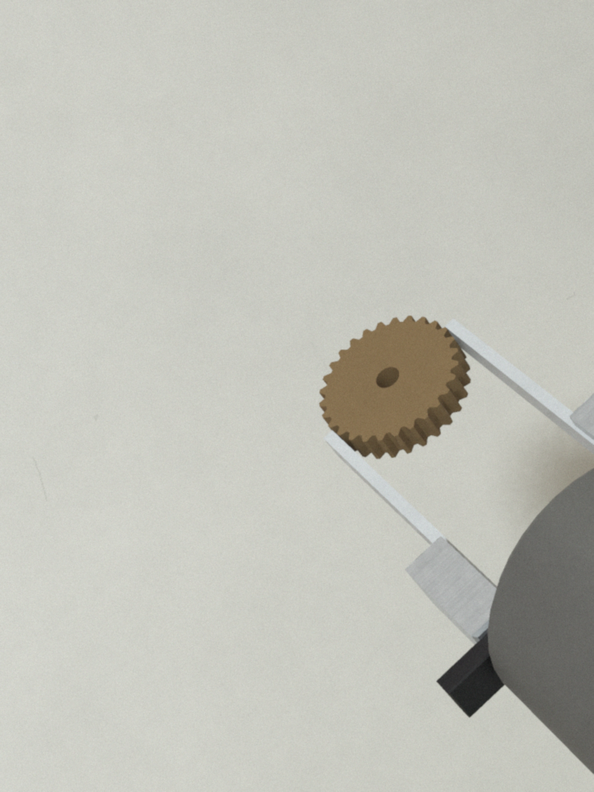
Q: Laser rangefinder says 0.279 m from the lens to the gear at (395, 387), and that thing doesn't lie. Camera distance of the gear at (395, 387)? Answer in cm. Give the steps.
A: Depth ≈ 27.9 cm, as given
No estimate is needed, so the answer is 27.9 cm.
